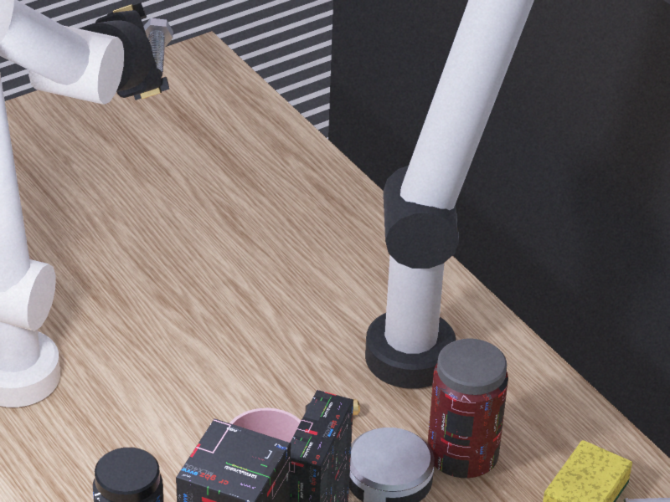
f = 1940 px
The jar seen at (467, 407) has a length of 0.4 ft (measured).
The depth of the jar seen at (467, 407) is 5.2 ft.
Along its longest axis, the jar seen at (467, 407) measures 0.4 ft.
